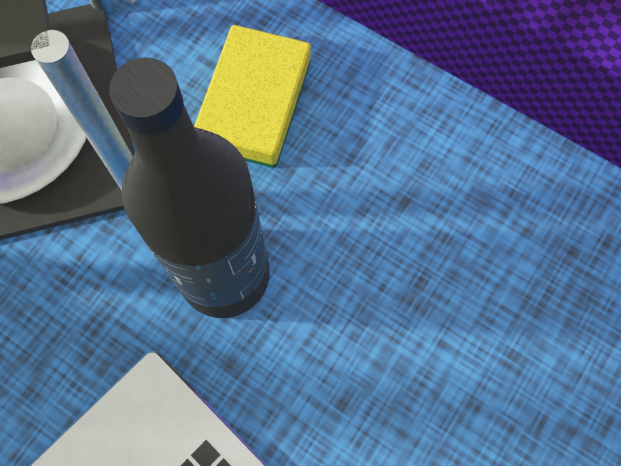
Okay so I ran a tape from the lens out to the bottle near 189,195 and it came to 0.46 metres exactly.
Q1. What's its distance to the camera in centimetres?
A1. No need to estimate: it's 46 centimeters.

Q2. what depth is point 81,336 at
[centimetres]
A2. Depth: 69.3 centimeters.

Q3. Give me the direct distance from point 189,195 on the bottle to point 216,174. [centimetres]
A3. Straight line: 2.3 centimeters.

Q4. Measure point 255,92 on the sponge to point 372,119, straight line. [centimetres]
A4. I get 12.3 centimeters.

